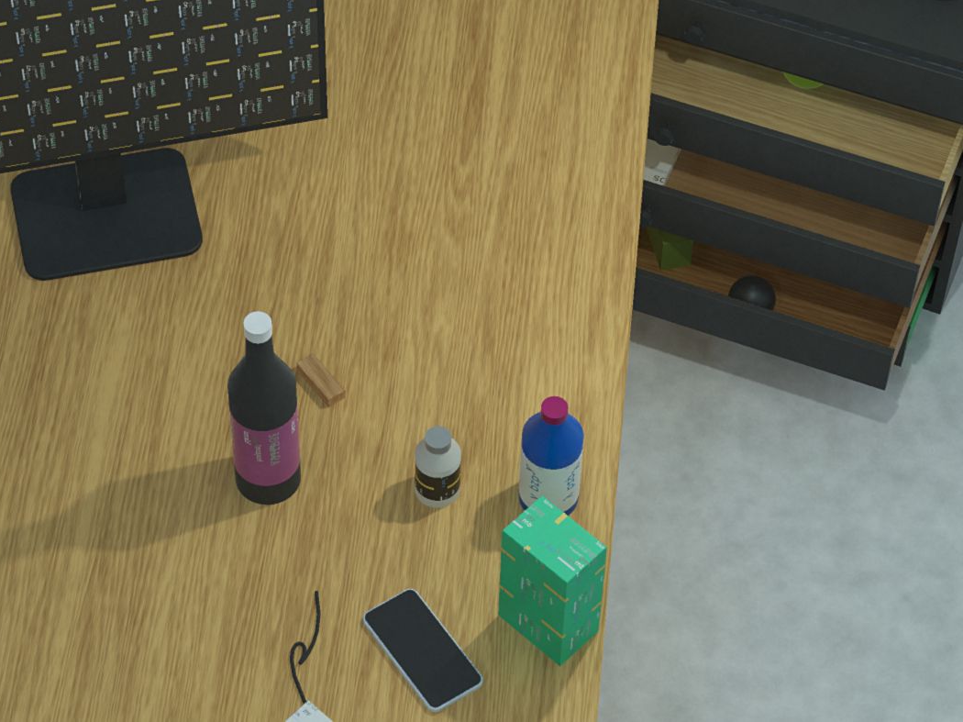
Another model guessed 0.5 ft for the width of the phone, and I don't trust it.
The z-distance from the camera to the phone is 10.9 ft.
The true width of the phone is 0.2 ft.
